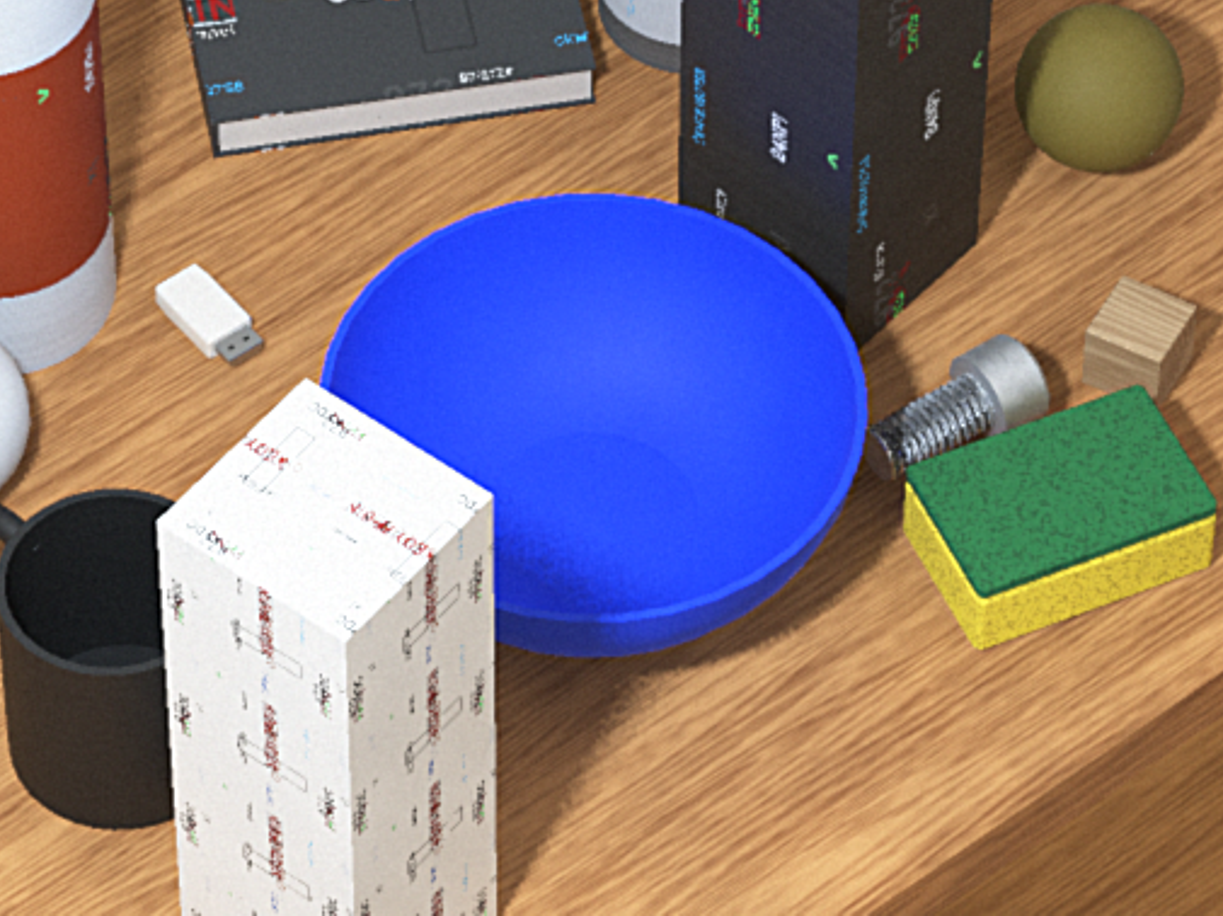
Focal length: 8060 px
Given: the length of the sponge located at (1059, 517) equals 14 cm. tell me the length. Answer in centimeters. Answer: 14 cm
